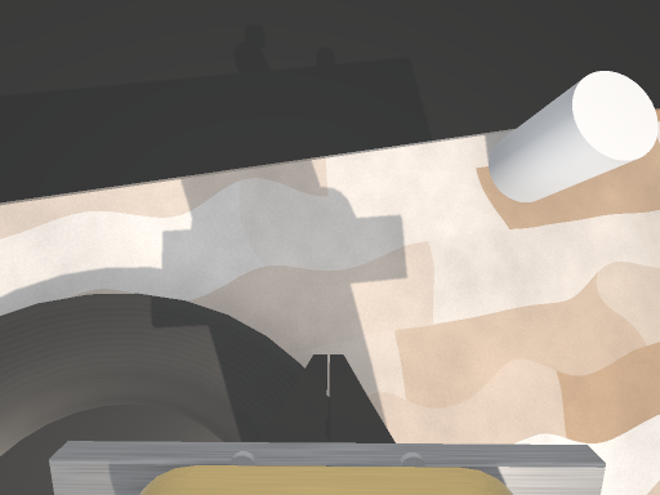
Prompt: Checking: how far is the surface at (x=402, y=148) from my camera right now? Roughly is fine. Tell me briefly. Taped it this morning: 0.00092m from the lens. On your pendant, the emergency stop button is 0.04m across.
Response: Roughly 0.18m. The 0.00092m figure must have the wrong number or unit.

